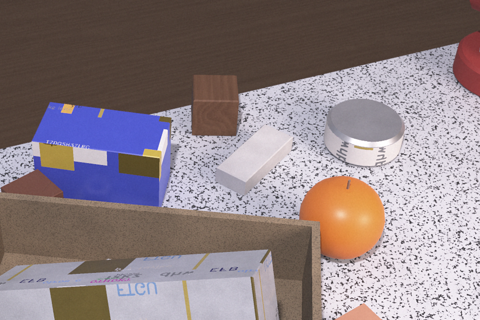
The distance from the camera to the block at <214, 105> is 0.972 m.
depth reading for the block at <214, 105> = 0.972 m
